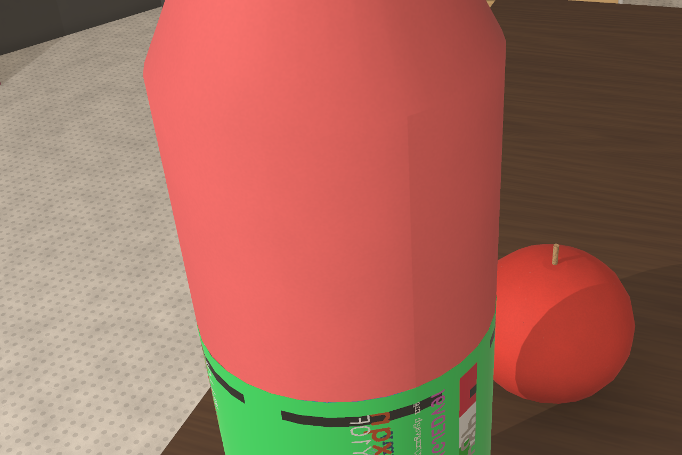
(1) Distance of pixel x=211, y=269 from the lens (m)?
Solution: 0.208 m
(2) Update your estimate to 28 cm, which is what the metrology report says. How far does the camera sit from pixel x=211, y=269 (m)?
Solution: 0.28 m
